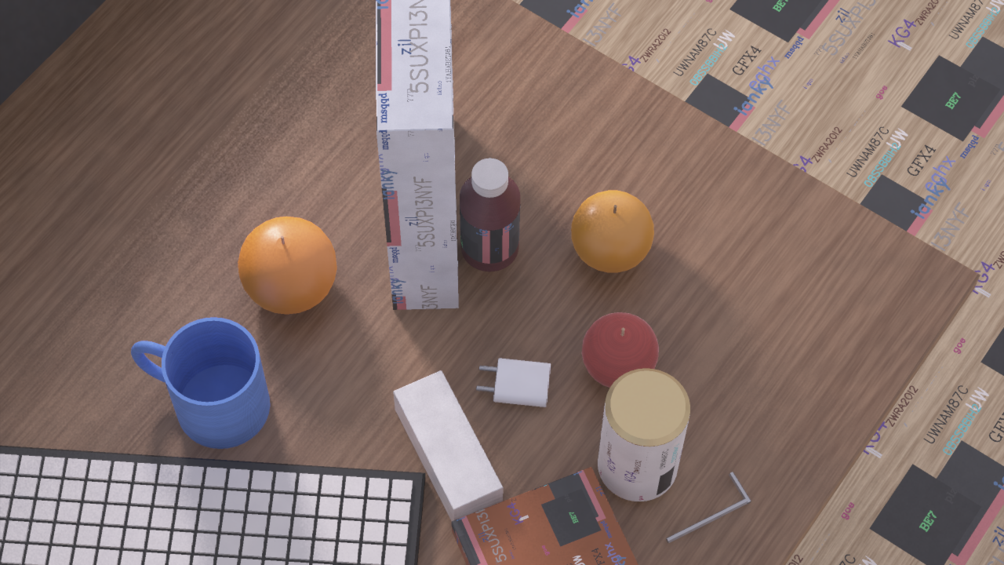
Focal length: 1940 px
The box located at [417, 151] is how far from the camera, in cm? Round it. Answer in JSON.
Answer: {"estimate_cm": 145}
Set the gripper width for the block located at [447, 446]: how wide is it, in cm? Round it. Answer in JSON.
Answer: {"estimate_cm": 5}
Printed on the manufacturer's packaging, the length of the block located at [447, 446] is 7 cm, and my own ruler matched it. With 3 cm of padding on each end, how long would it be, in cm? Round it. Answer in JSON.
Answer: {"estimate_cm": 13}
